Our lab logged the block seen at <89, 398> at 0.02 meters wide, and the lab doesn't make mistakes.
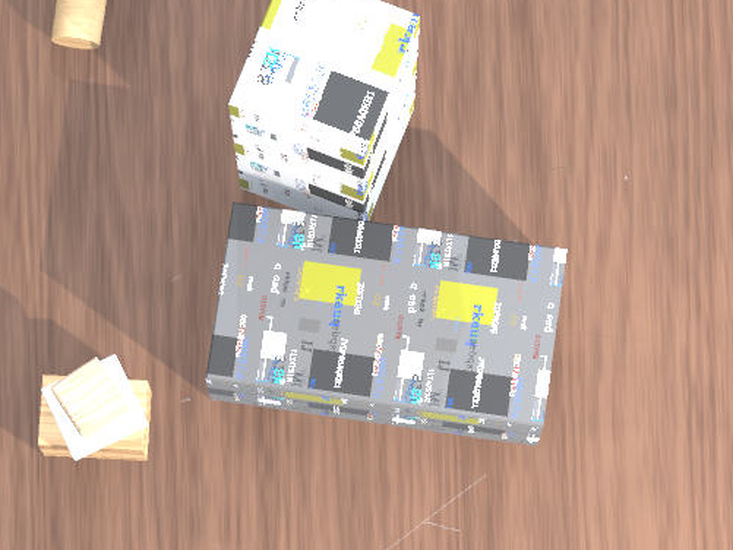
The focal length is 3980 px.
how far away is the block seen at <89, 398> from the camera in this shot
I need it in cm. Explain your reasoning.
Real size = 2.0 cm (your figure)
Endpoints: (66, 413), (113, 382)
Size in pixels = √((113 - 66)² + (413 - 382)²) = 56 px
Distance from the camera = focal length × real size / size in pixels = 3980 × 2.0 / 56 = 142.1 cm
